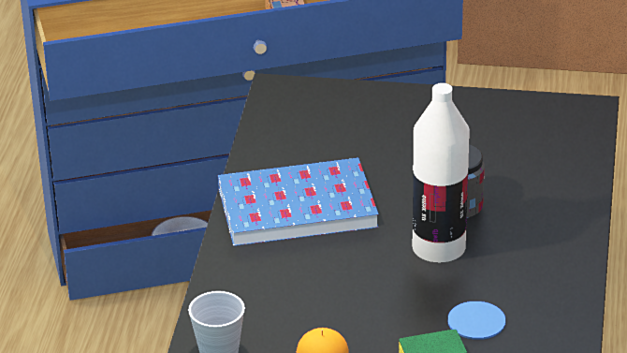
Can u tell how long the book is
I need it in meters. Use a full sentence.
The true length of the book, not its pixel size, is 0.25 meters.
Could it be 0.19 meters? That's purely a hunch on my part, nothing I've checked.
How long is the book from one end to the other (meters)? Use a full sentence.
The span of the book along its longest direction is 0.25 meters.
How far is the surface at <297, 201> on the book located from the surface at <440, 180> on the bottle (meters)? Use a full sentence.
In the real scene, the surface at <297, 201> on the book and the surface at <440, 180> on the bottle are separated by 0.3 meters, point to point.
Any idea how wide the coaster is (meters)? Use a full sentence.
For the coaster, the width is 0.09 meters.
